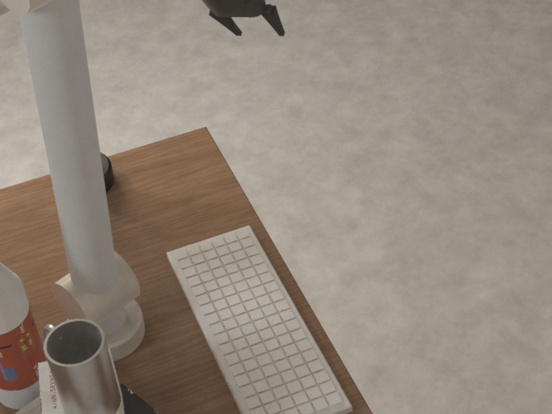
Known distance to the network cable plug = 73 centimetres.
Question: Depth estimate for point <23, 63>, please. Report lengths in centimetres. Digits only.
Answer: 300.4

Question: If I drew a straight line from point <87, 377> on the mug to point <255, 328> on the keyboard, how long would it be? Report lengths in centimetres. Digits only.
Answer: 35.2

